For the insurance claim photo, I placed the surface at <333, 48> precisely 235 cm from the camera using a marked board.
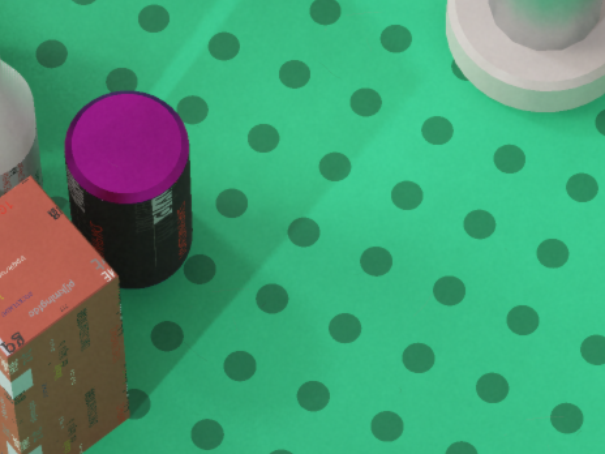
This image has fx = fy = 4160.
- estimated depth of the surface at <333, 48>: 235 cm
